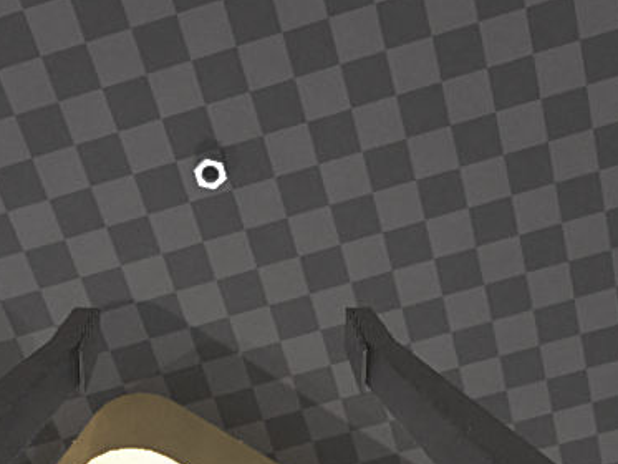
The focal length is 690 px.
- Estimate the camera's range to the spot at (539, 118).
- 328 millimetres
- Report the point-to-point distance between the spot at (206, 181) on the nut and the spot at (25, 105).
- 88 millimetres
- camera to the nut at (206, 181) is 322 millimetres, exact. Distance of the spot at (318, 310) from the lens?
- 359 millimetres
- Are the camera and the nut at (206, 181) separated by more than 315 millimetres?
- yes
